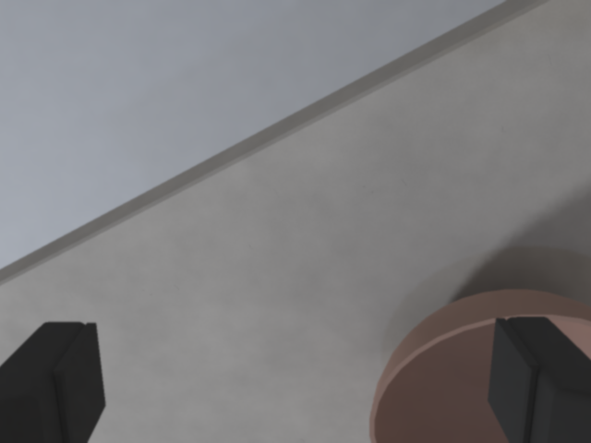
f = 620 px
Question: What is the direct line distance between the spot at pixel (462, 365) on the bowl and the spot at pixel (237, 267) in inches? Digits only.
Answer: 6

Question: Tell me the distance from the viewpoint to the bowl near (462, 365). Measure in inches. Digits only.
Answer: 16

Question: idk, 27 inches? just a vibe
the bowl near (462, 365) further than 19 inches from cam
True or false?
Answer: False

